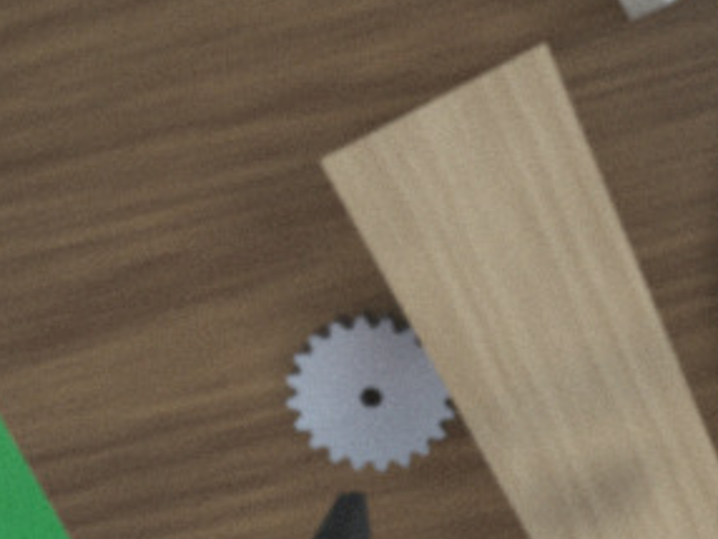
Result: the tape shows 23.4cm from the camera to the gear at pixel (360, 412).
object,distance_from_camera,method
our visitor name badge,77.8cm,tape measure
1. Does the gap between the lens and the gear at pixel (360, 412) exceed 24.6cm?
Nope.
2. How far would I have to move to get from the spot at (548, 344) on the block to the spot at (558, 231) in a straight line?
Straight line: 2.8cm.
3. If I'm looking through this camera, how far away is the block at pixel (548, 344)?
16.4cm from the camera.
